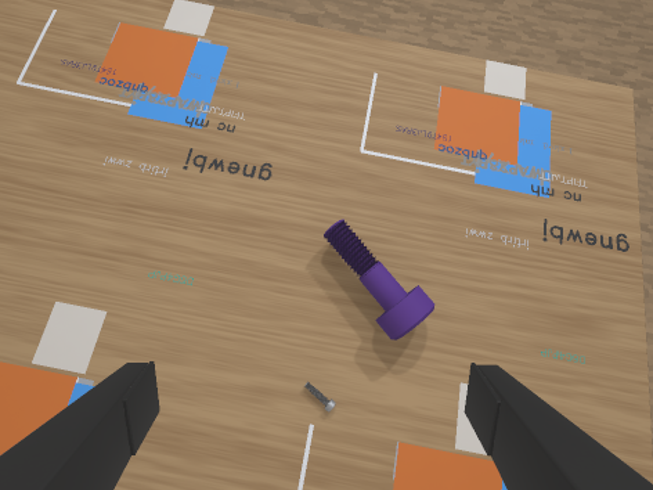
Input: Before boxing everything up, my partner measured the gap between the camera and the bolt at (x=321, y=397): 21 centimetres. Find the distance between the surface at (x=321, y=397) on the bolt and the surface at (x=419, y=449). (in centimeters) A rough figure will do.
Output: about 6 centimetres
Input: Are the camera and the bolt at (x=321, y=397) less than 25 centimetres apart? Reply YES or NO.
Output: YES
